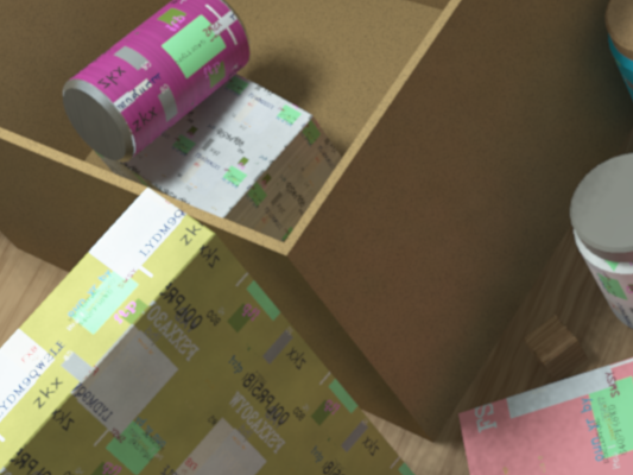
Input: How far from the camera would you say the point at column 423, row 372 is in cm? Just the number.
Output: 104.1
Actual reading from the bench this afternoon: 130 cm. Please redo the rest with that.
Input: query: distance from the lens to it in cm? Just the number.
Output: 130
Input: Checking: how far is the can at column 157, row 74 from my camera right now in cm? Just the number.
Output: 143.3
